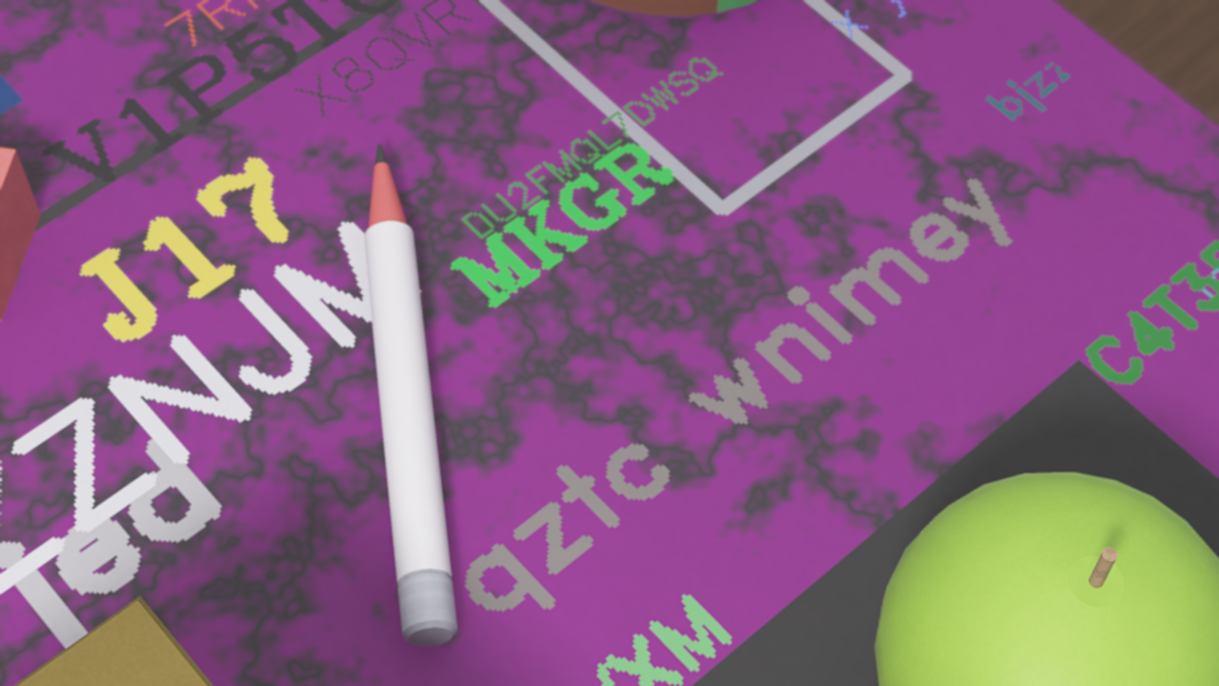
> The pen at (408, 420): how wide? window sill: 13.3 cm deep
1 cm
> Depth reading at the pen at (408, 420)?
40.3 cm
